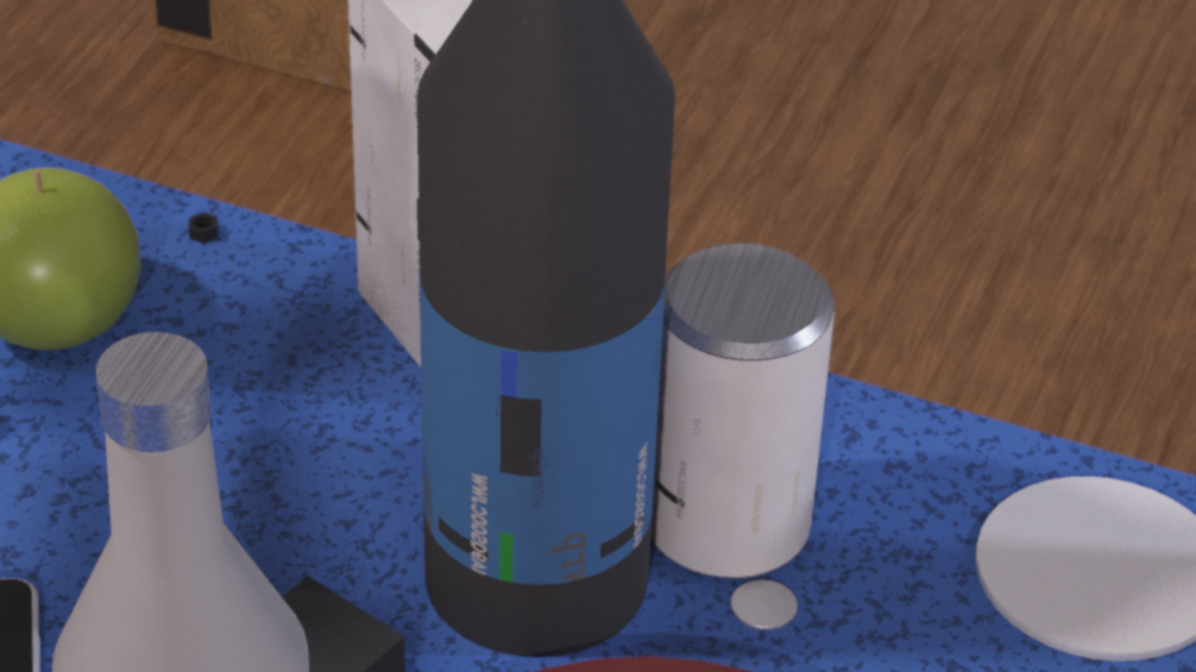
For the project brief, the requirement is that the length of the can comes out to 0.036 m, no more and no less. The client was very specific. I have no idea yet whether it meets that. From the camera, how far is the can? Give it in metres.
1.088

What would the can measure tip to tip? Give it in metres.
0.132

